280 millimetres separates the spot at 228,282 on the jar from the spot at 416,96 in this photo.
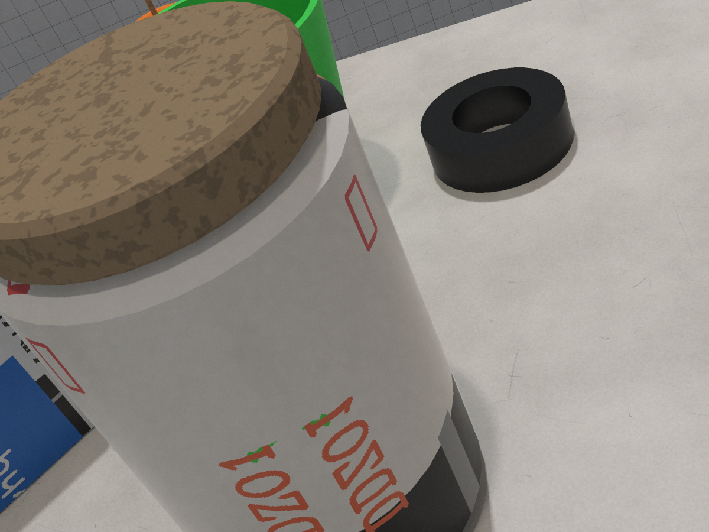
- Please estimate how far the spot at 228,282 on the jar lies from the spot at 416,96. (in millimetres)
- 280 millimetres
